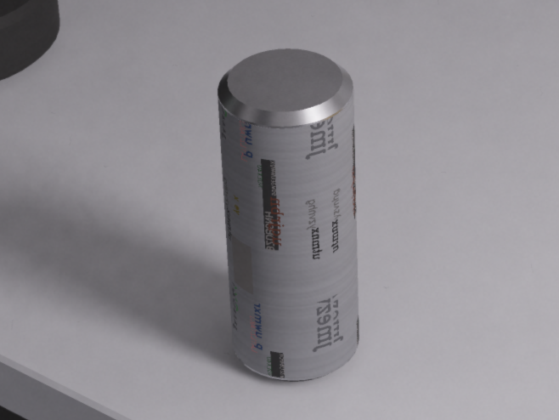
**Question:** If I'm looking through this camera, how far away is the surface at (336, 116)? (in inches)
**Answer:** 37.9 in.

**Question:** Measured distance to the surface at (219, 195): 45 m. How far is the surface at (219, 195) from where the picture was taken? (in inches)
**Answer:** 45 m can't be right. It looks like about 45 in.

